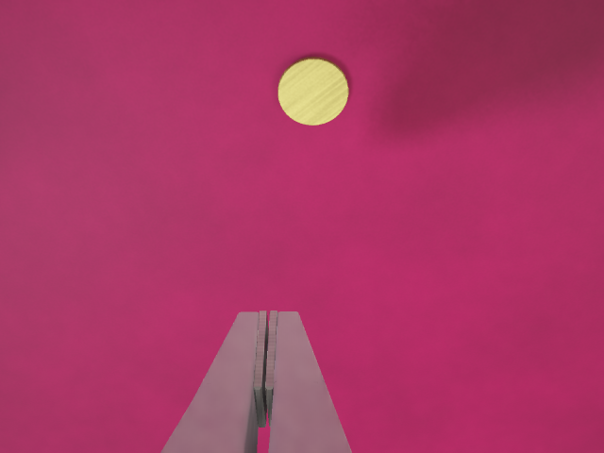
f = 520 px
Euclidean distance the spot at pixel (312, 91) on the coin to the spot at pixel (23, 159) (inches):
4
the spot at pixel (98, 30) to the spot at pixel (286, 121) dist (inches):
2
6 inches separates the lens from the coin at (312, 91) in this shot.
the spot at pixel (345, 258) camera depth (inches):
8
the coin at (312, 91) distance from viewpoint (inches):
6
